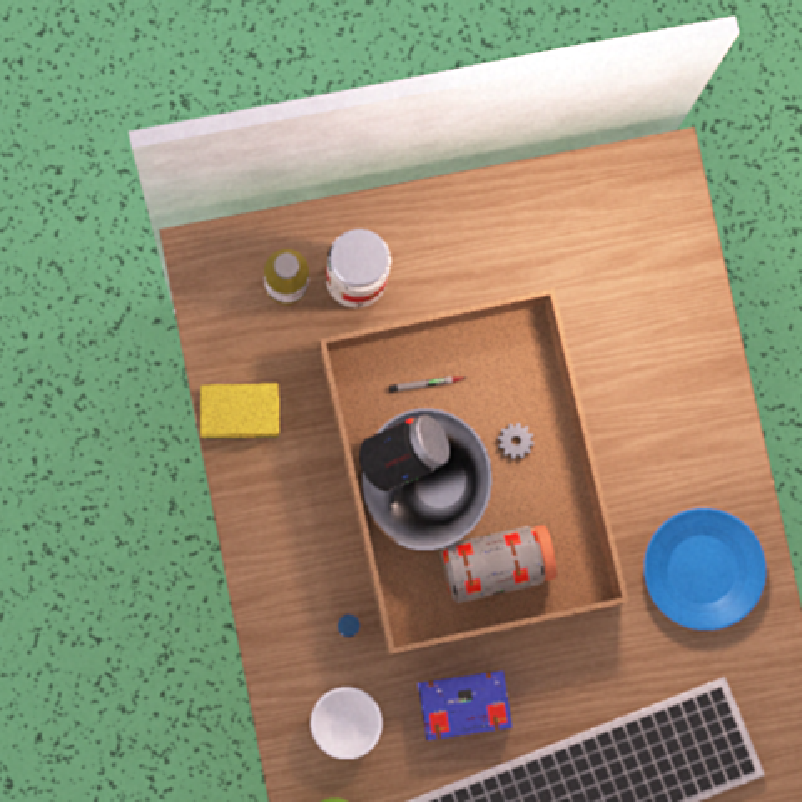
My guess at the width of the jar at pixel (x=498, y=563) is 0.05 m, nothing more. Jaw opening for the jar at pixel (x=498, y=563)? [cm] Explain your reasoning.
Depth ≈ 309.2 cm
Endpoints: (492, 535), (505, 592)
Apparent span = √((505 - 492)² + (592 - 535)²) = 58 px
Focal length ≈ 2510 px
Physical span = depth · apparent span / focal length = 309.2 · 58 / 2510 = 7.1 cm
